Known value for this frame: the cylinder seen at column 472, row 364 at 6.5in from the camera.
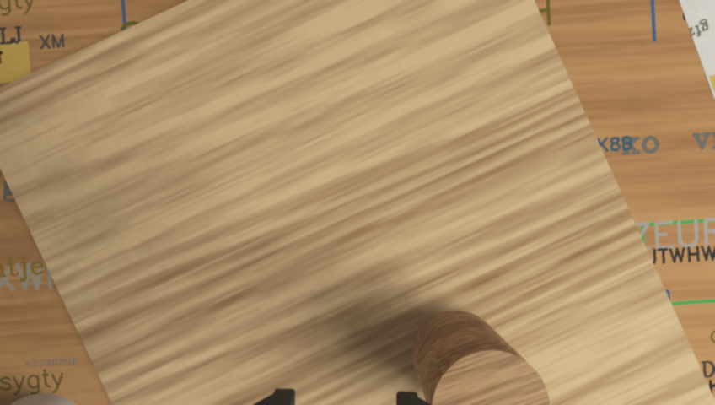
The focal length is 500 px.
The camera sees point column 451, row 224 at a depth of 8.7in.
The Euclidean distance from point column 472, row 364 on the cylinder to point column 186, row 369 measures 5.1in.
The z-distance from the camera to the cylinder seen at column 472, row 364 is 6.5in.
